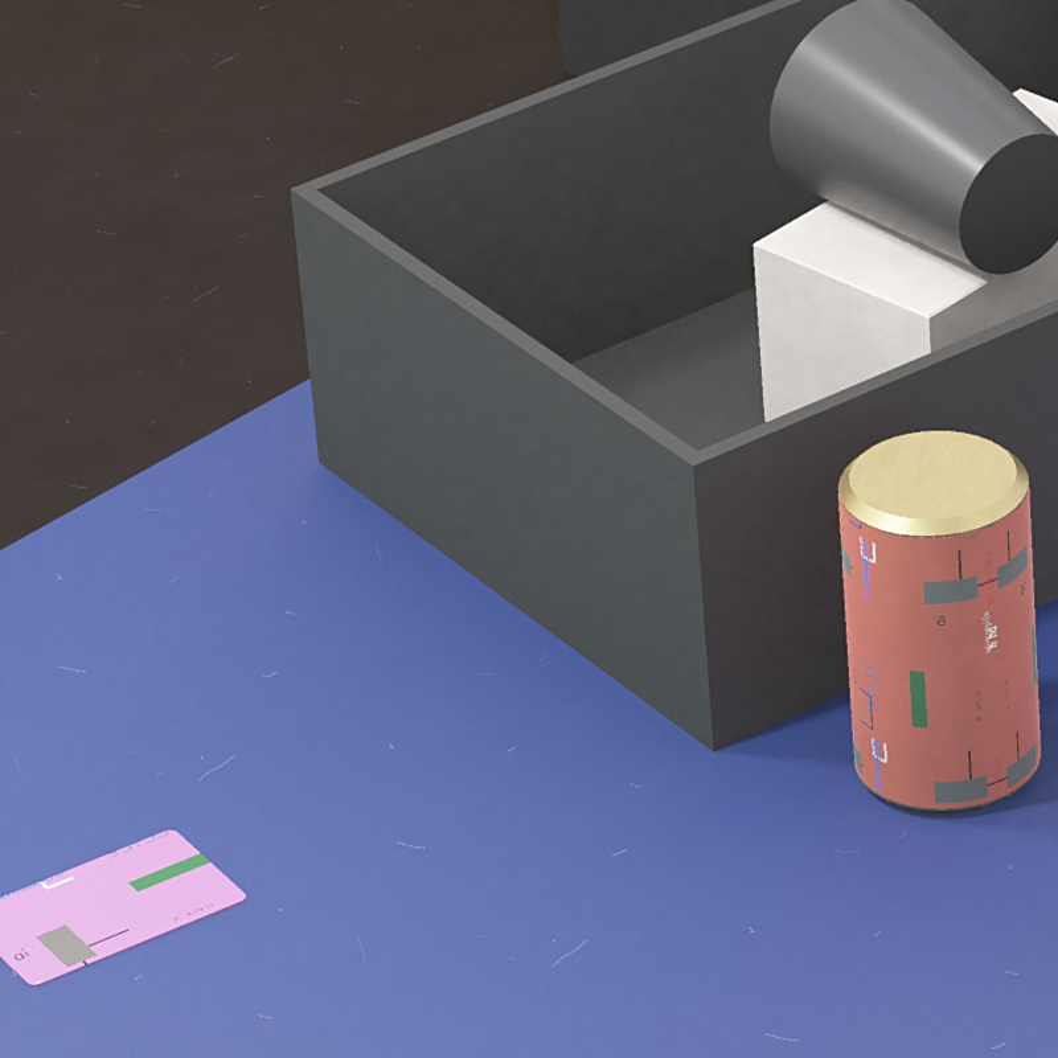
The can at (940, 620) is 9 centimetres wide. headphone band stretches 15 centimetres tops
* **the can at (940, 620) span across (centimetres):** 9
